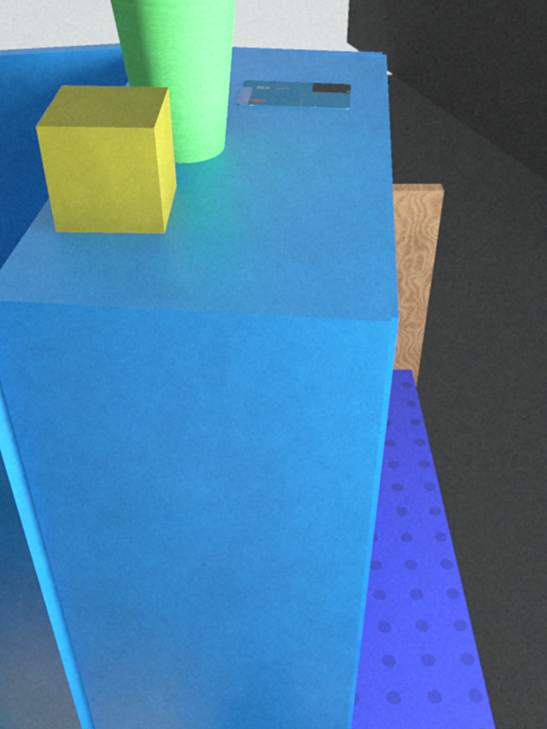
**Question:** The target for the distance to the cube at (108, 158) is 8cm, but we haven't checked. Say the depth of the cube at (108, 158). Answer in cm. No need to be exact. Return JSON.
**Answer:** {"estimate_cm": 44}

